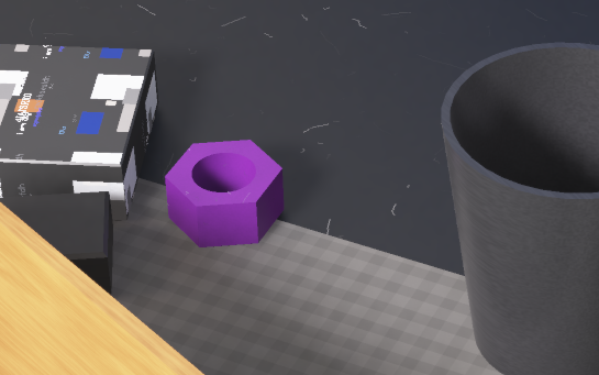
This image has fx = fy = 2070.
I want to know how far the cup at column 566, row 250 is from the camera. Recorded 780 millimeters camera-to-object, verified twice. 780 millimeters.
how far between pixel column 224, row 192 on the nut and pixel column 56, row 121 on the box Roughly 88 millimeters.
